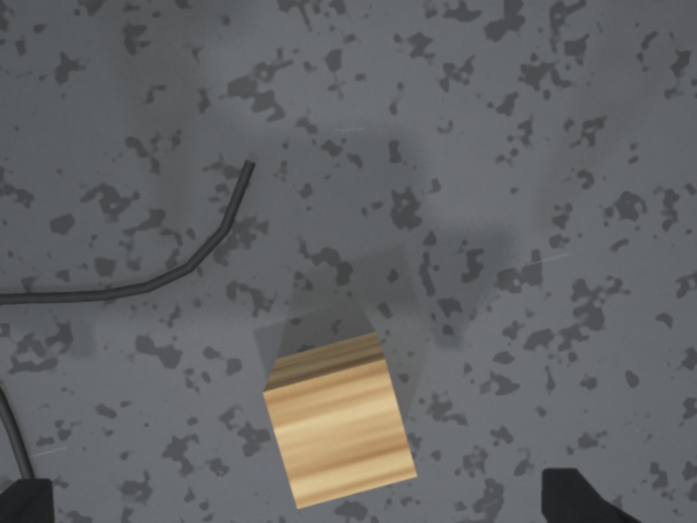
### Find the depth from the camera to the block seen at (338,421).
Around 14 cm.

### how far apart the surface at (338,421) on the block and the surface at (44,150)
Estimated: 11 cm.

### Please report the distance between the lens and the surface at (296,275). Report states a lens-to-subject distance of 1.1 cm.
That 1.1 cm doesn't fit this picture. I'd estimate 17 cm.

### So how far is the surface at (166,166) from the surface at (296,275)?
The distance is about 5 cm.

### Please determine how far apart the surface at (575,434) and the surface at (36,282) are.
Approximately 17 cm.

